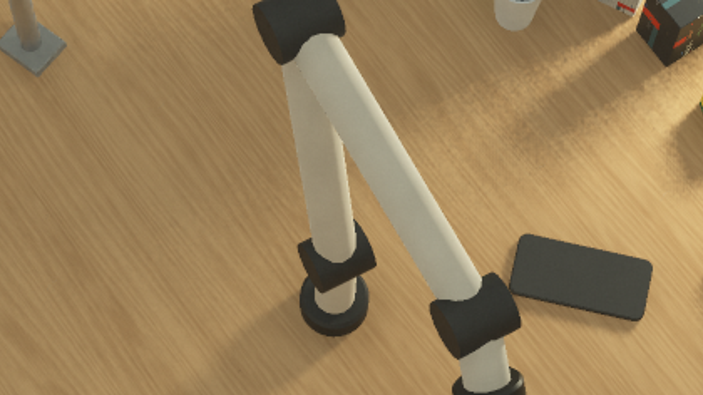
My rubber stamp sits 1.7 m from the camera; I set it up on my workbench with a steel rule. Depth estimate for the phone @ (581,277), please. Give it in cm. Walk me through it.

Physical span ≈ 15.6 cm
Edges: (515, 263), (646, 291)
Apparent span = sqrt((646 - 515)^2 + (291 - 263)^2) = 134 px
Focal length ≈ 2040 px
Distance = focal length * physical span / apparent span = 2040 * 15.6 / 134 = 237.5 cm
